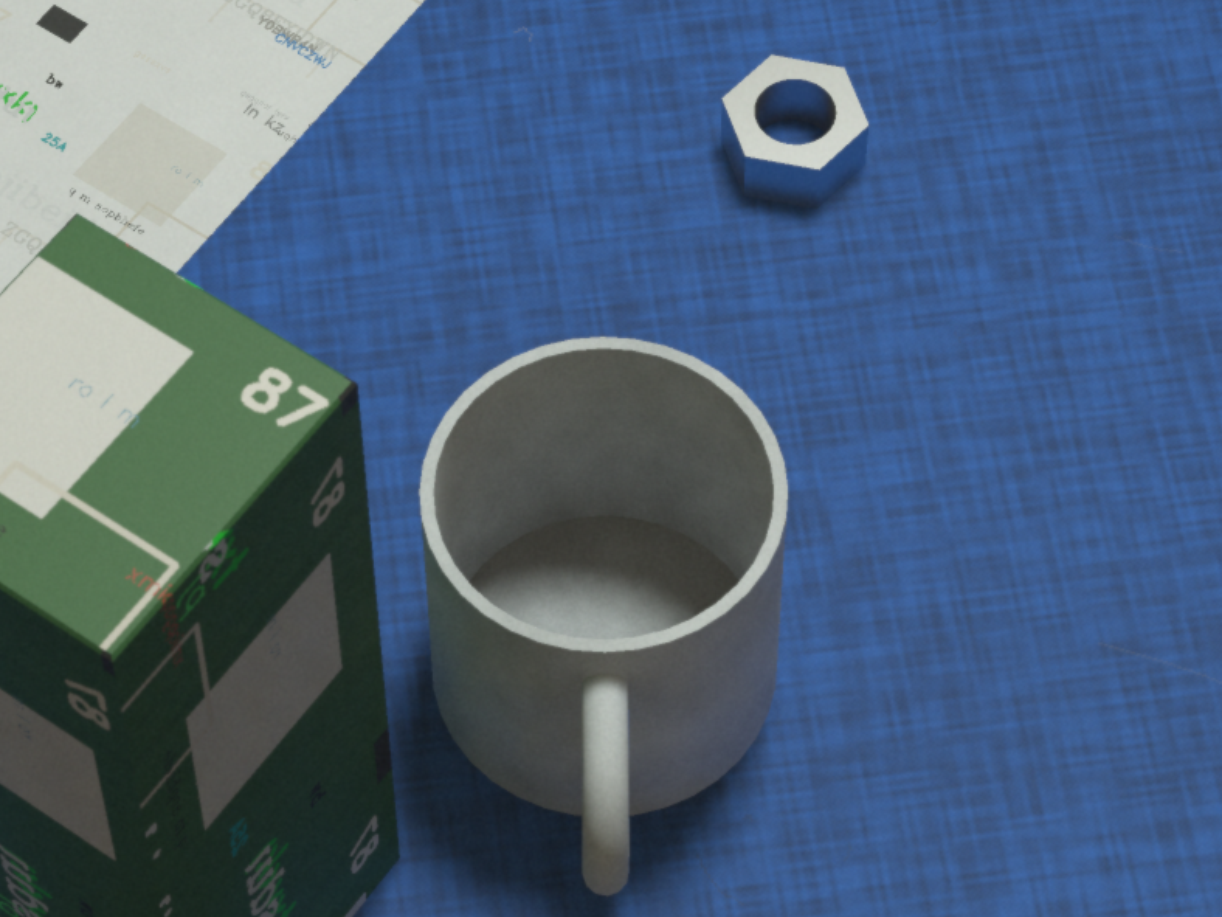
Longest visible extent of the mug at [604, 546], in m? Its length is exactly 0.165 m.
0.165

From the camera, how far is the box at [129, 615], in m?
1.029

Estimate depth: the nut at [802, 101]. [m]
1.434

